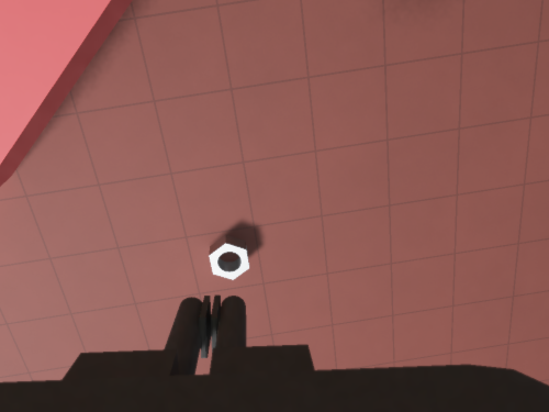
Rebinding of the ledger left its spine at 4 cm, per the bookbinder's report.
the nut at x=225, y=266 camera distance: 22 cm.
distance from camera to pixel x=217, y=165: 21 cm.
